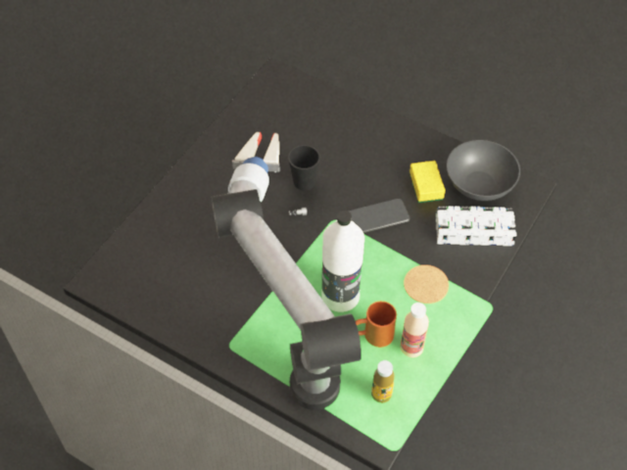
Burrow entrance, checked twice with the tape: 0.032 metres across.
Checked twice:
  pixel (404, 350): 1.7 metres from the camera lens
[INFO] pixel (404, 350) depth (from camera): 1.7 metres
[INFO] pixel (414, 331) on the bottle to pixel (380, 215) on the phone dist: 0.3 metres
